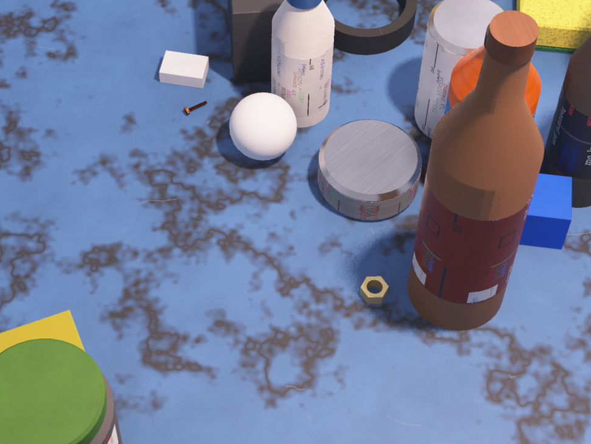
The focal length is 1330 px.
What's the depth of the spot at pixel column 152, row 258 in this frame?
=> Roughly 107.3 centimetres
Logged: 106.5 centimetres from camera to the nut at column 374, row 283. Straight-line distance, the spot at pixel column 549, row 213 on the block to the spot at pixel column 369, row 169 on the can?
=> Roughly 14.8 centimetres
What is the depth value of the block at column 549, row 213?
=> Roughly 106.1 centimetres
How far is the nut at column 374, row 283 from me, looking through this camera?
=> 106.5 centimetres
